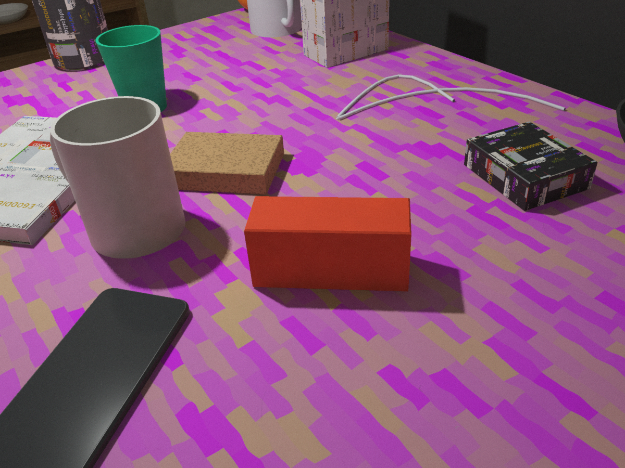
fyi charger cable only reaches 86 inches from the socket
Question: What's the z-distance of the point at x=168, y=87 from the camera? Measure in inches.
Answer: 30.2 inches

